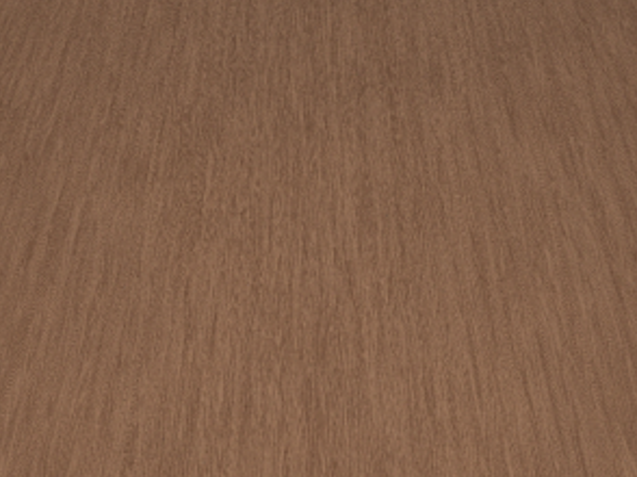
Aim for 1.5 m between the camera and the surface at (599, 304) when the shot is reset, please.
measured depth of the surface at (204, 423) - 1.44 m
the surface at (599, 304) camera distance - 1.64 m
